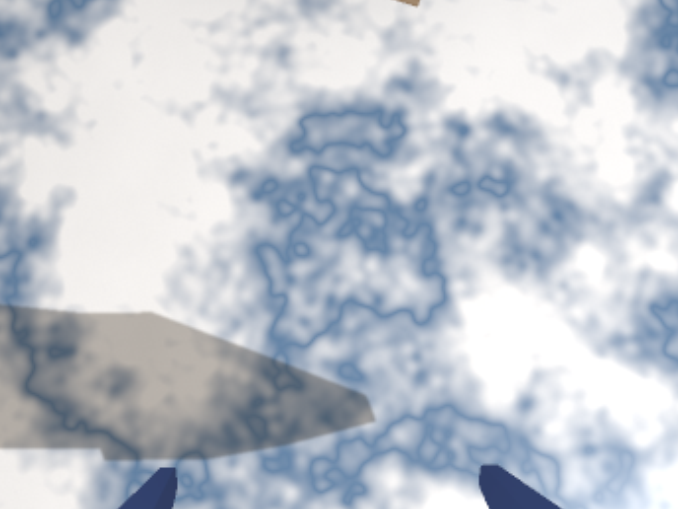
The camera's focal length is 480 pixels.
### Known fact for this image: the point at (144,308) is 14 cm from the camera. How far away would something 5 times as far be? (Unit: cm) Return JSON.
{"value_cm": 70}

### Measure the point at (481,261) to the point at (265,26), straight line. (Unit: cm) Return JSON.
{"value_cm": 10}

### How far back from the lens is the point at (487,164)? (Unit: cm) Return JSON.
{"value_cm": 16}

